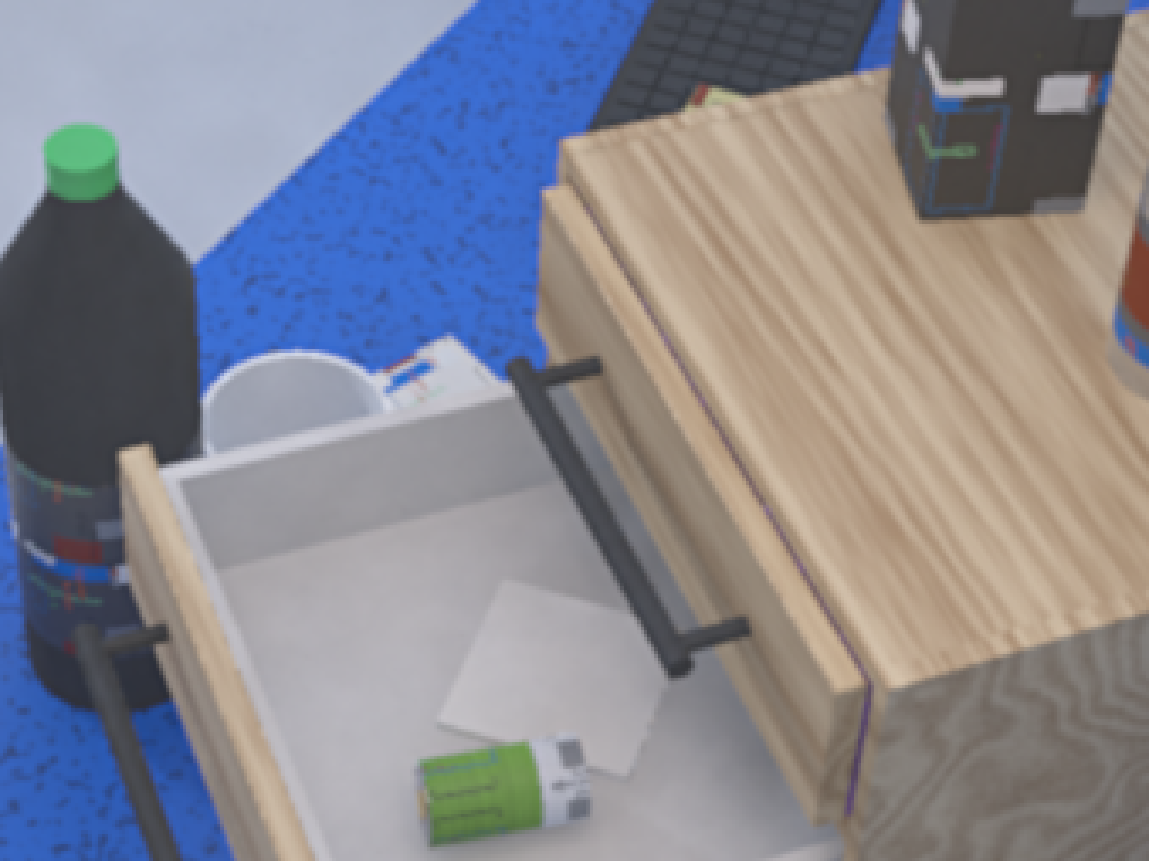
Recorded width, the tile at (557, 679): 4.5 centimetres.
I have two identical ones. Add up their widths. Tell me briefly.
That would be 9 centimetres.
